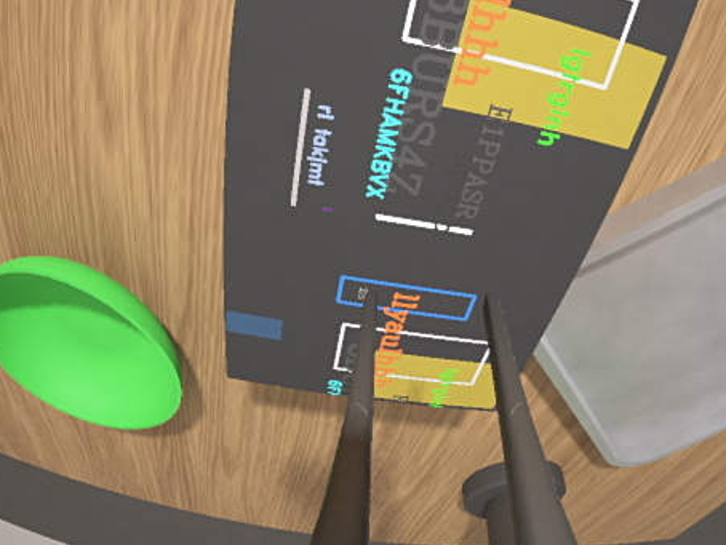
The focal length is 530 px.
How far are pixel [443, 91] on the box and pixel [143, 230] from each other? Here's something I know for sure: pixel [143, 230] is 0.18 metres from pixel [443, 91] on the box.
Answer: 0.18 metres
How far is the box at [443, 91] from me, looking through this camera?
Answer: 0.146 metres
